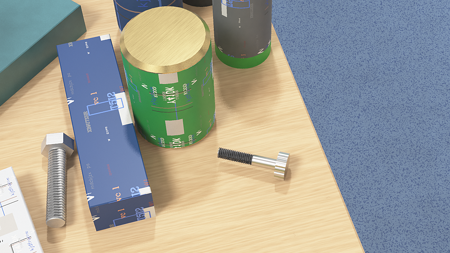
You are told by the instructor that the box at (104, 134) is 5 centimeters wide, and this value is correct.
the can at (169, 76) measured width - 7 centimeters
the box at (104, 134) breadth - 5 centimeters
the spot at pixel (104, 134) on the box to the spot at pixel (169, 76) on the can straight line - 9 centimeters
